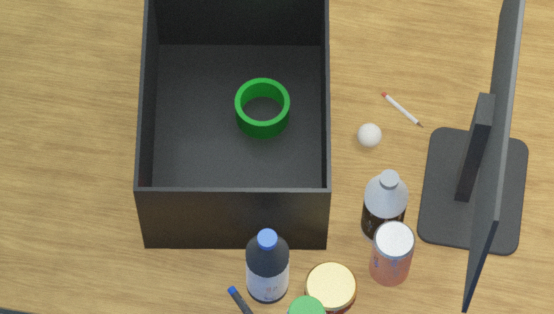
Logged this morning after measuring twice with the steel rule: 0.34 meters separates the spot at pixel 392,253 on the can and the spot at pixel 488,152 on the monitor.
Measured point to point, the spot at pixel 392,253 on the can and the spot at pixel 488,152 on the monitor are 0.34 meters apart.
